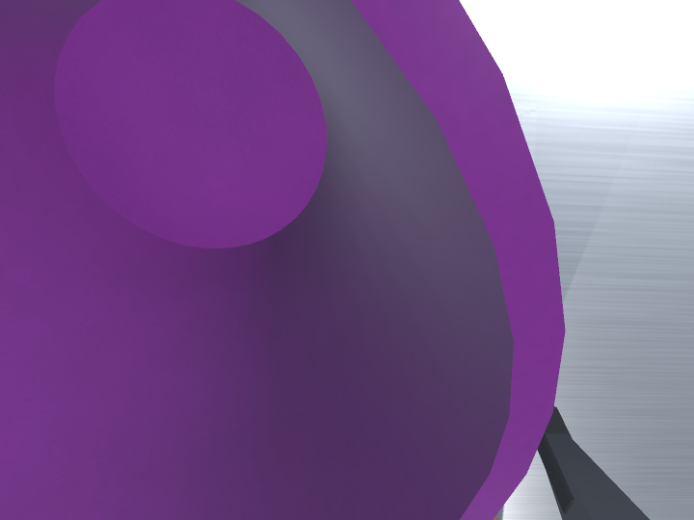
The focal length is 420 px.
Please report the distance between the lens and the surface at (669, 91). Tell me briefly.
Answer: The surface at (669, 91) sits 9.3 cm from the camera.
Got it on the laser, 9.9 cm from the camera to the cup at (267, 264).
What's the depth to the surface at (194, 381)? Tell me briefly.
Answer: Measured from the camera, the surface at (194, 381) is 8.1 cm away.
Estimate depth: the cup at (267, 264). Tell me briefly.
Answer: Along the camera's viewing axis, the cup at (267, 264) is 9.9 cm out.
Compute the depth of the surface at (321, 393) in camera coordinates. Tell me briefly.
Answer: Seen from the camera, the surface at (321, 393) lies at a depth of 6.6 cm.
